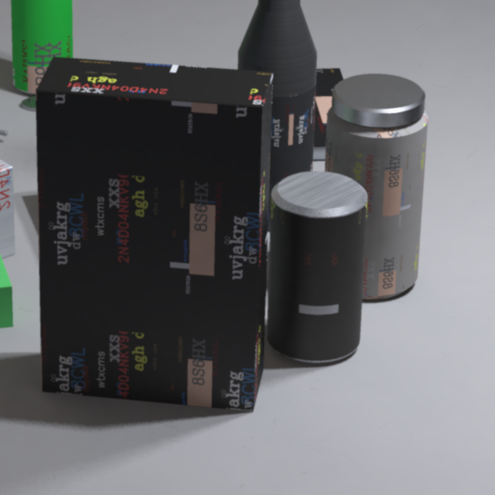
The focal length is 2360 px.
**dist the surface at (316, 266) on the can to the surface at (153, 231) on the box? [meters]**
0.13

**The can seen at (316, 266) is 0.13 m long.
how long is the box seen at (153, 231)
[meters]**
0.23

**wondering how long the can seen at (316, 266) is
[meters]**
0.13

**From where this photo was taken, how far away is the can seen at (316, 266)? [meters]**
1.56

